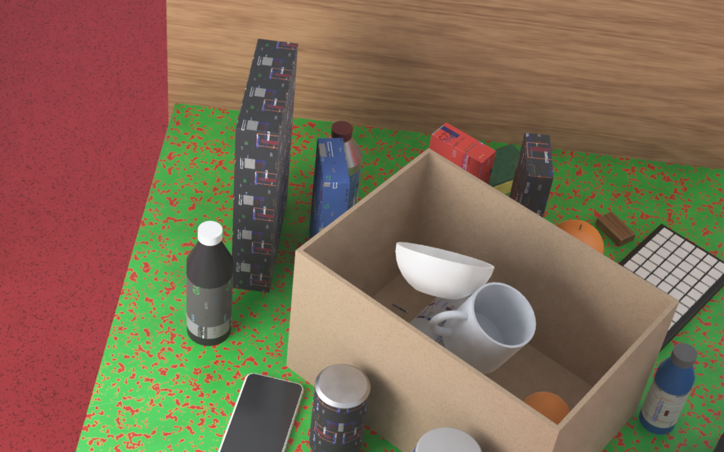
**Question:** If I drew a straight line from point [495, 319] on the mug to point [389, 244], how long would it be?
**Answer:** approx. 20 cm

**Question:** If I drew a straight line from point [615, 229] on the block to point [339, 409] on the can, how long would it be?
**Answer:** approx. 60 cm

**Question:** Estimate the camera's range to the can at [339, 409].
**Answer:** approx. 152 cm

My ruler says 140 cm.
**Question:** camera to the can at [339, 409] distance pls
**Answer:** 140 cm

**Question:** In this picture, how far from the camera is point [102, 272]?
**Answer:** approx. 248 cm

